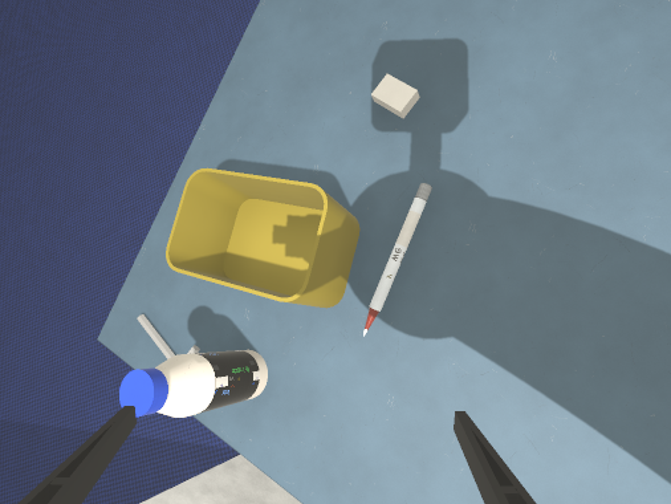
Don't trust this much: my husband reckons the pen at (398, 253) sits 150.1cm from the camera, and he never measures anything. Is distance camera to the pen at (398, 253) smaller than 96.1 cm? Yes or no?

Yes.

